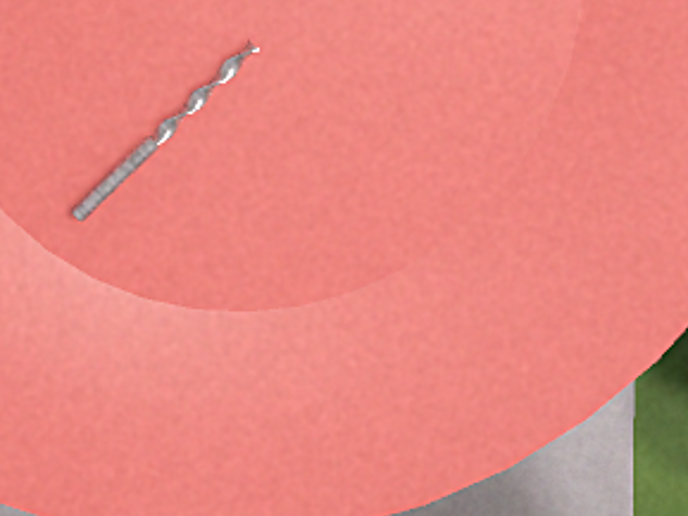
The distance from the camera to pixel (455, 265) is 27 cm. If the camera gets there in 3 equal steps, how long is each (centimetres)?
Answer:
9 cm
